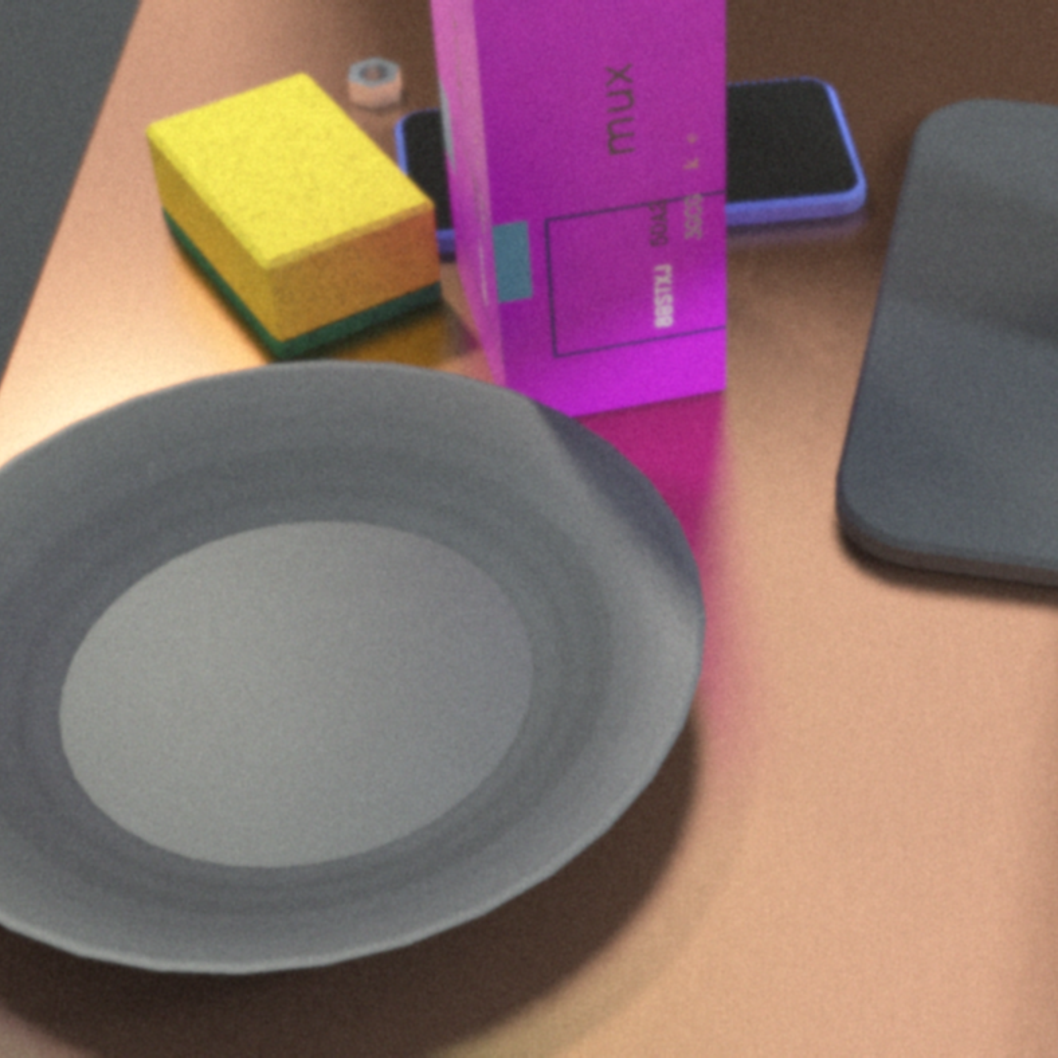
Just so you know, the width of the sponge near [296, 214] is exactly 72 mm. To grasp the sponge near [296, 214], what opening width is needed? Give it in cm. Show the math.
True size: about 7.2 cm (your figure)
So the width is 7.2 cm.
